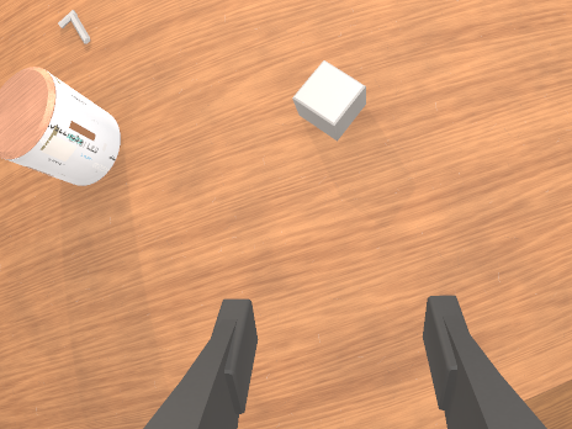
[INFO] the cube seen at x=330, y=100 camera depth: 33 cm.
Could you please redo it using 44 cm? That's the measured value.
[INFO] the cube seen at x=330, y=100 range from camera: 44 cm.
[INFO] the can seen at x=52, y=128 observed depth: 40 cm.
